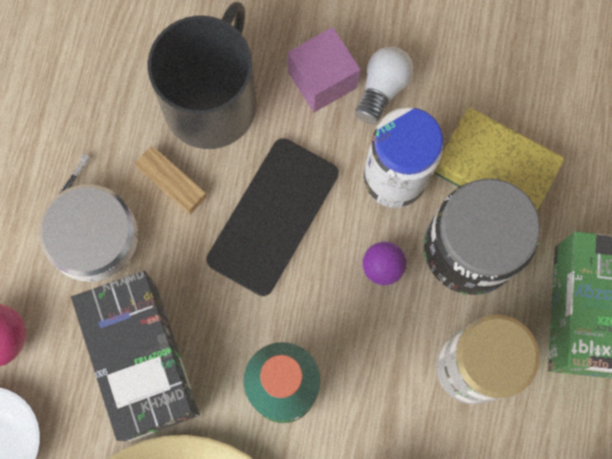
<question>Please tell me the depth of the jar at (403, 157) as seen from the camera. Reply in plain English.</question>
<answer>Roughly 0.807 m.</answer>
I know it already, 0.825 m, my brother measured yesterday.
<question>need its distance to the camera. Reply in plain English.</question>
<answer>Depth: 0.825 m.</answer>
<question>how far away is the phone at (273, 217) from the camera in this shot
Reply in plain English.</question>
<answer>Depth: 0.935 m.</answer>
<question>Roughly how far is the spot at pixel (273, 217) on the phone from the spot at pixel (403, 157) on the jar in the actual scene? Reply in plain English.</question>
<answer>It comes to 0.165 m.</answer>
